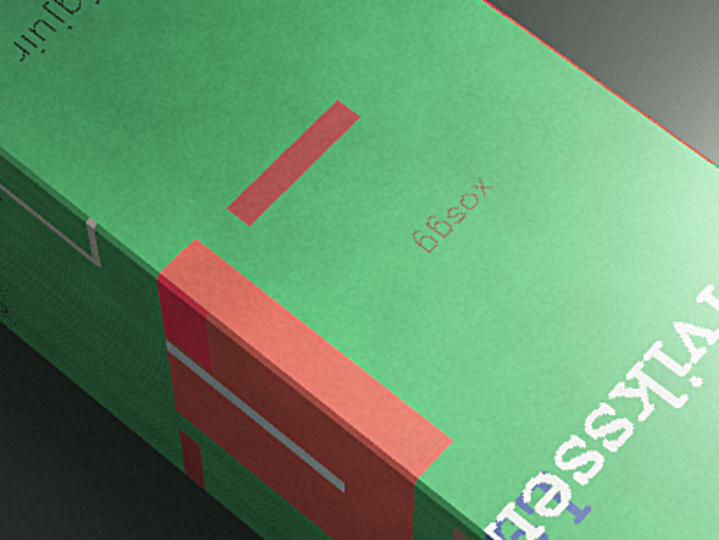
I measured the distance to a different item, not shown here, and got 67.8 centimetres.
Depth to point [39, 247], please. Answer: 43.3 centimetres
